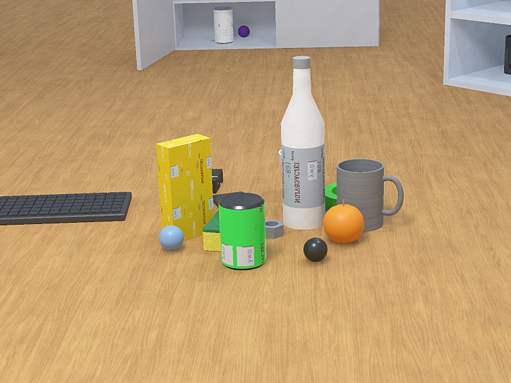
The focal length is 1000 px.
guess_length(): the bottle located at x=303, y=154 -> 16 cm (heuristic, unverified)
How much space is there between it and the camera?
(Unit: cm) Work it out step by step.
True size ≈ 30.6 cm
Edge pixels: (301, 56), (303, 229)
Apparent size = √((303 − 301)² + (229 − 56)²) = 173 px
Distance = focal length × true size ÷ apparent size = 1000 × 30.6 ÷ 173 = 176.9 cm
